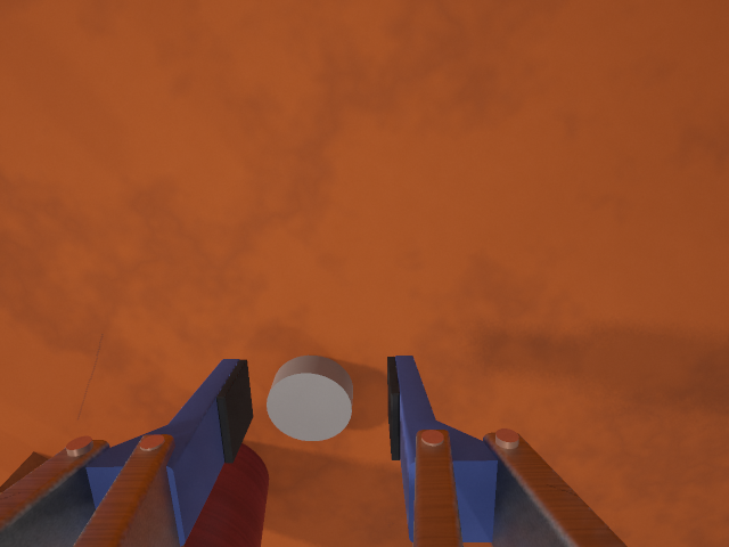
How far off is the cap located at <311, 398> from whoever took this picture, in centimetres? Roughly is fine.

19cm.

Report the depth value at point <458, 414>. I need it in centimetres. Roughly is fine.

20cm.

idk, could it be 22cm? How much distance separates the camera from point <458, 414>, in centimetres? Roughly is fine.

20cm.

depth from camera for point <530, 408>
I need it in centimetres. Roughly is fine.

20cm.

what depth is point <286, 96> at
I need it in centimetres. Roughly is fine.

15cm.

